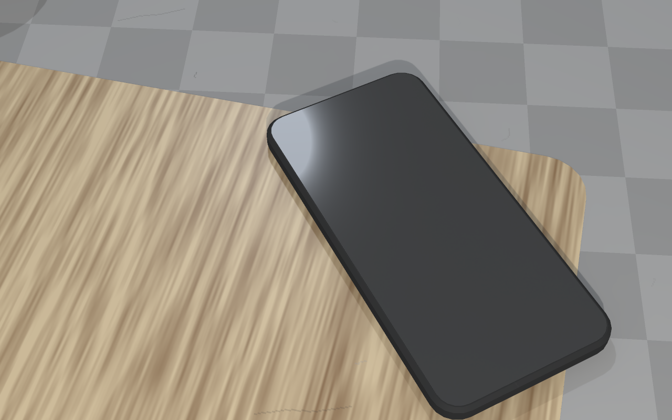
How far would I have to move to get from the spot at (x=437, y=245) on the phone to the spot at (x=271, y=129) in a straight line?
approximately 87 millimeters
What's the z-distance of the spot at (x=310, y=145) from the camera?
approximately 408 millimeters
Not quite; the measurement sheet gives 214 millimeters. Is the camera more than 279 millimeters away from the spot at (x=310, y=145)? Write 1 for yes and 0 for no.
0
